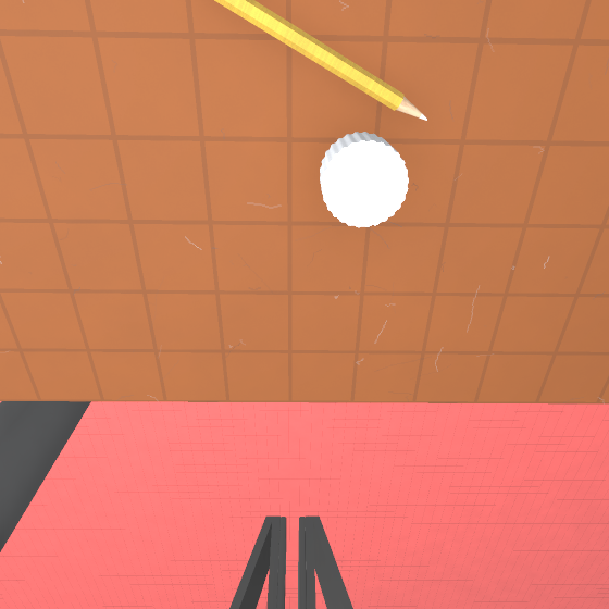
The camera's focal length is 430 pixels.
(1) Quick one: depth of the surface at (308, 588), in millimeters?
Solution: 96 mm
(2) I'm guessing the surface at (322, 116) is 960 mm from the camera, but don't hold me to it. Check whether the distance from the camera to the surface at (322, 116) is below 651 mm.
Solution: yep
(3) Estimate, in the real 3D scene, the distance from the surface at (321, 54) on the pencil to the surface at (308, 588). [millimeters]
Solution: 212 mm
